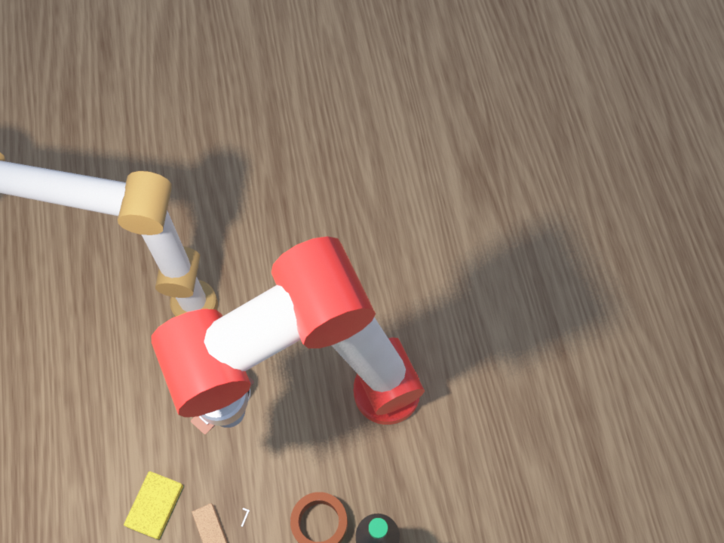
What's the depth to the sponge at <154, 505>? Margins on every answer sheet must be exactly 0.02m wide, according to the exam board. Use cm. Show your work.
True size ≈ 7.5 cm
Endpoints: (136, 497), (171, 513)
Size in the image = √((171 - 136)² + (513 - 497)²) = 38 px
Focal length ≈ 850 px
Distance from the camera = focal length · true size / size in the image = 850 · 7.5 / 38 = 167.8 cm
